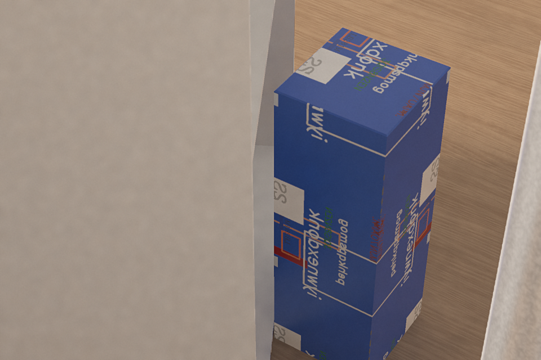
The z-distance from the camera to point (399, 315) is 76.6 cm.
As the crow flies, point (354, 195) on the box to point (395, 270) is 8.1 cm.
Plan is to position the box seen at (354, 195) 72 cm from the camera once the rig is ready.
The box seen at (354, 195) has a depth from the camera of 66.2 cm.
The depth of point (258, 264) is 83.3 cm.
